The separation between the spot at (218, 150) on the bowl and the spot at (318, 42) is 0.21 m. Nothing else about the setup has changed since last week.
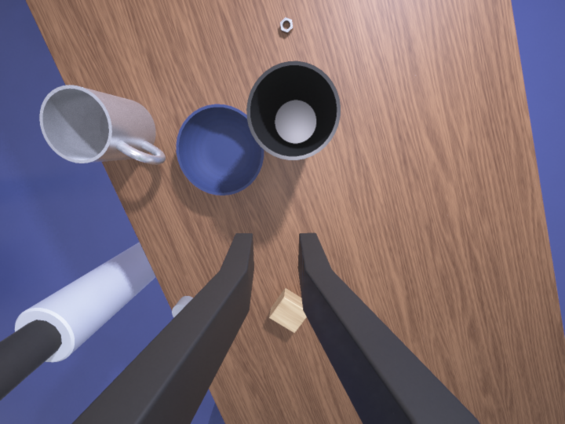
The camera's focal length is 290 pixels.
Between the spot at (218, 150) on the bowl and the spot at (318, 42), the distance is 0.21 m.
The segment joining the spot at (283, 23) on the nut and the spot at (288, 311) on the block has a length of 0.427 m.
